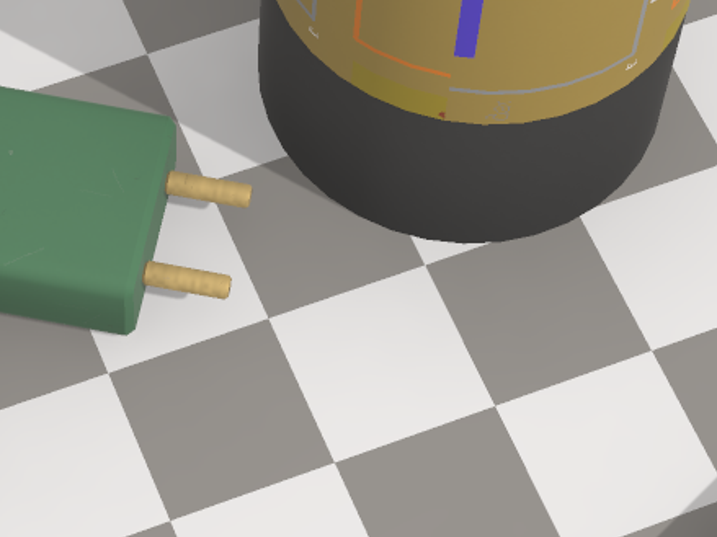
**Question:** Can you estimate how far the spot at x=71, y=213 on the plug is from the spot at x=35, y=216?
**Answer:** 0.6 cm

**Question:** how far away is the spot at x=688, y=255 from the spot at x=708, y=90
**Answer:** 3.6 cm

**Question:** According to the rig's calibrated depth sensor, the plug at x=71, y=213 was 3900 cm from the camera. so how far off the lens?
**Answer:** Roughly 50.1 cm. The 3900 cm figure must have the wrong number or unit.

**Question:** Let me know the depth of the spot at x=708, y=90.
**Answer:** 54.3 cm

